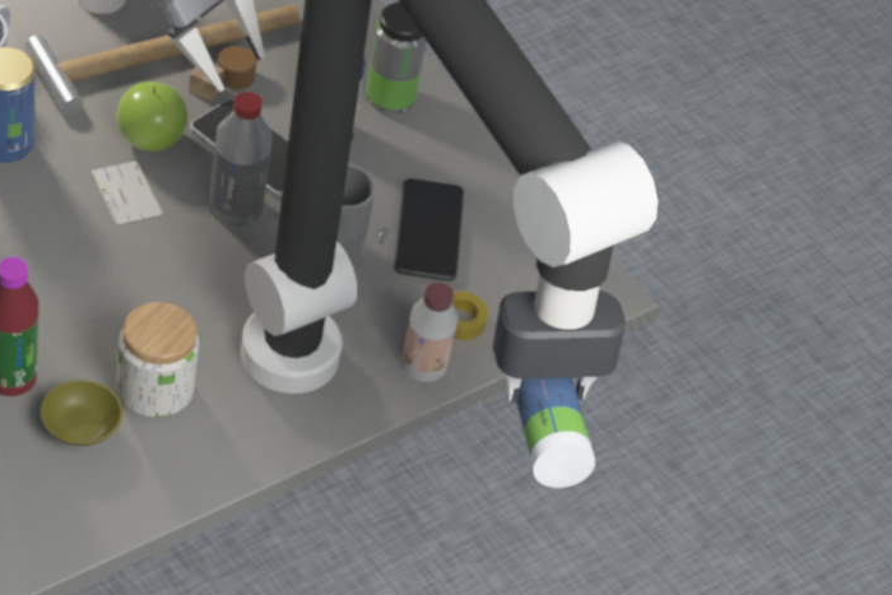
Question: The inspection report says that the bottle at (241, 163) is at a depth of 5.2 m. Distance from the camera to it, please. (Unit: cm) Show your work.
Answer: Depth = 520.0 cm, as given
There's nothing to calculate: the depth is 520.0 cm.
